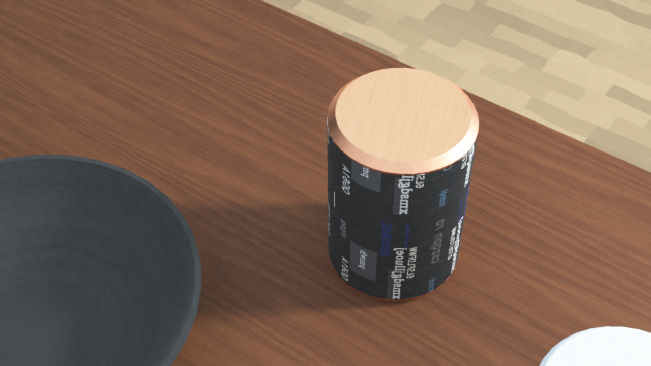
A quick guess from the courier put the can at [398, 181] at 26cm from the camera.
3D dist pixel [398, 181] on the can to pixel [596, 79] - 140.7cm
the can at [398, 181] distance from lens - 43.4cm
